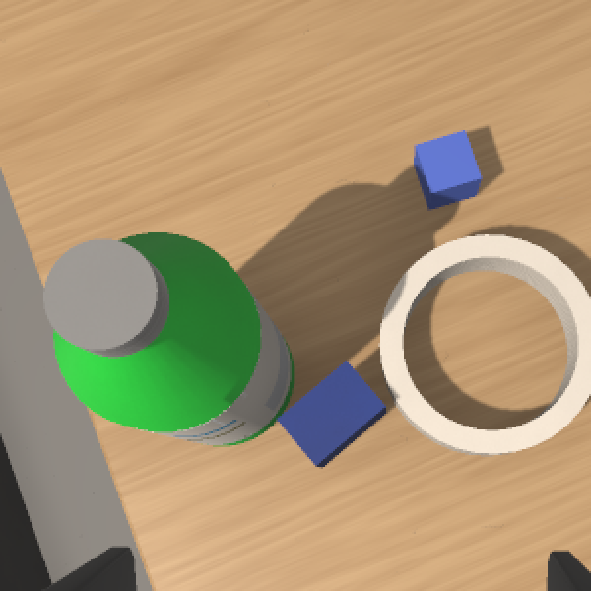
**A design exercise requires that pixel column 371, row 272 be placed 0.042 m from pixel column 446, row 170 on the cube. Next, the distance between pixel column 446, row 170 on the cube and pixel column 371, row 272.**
Approx. 0.058 m.

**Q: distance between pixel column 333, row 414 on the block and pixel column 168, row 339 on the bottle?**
Approx. 0.119 m.

